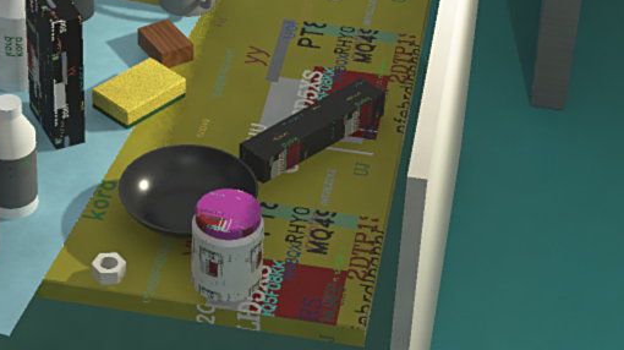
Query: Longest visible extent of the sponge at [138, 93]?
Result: 10 cm.
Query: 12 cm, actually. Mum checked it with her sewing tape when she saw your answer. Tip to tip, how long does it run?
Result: 12 cm.
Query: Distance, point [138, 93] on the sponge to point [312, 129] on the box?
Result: 25 cm.
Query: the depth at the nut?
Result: 242 cm.
